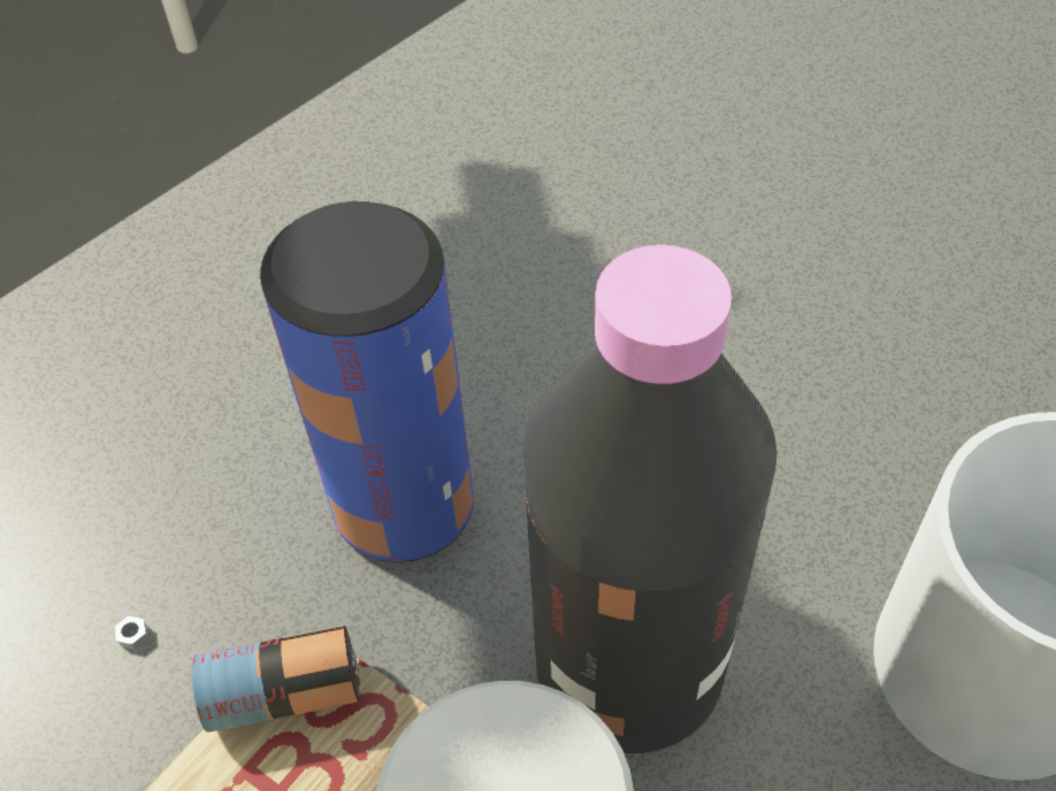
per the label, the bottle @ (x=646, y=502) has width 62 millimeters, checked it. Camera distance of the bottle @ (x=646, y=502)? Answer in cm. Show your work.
Physical size = 6.2 cm (from the question)
Opposite edges: (525, 499), (767, 499)
Size in pixels = 767 − 525 = 242 px
Focal length ≈ 1210 px
Depth = focal length × physical size / size in pixels = 1210 × 6.2 / 242 = 31.0 cm
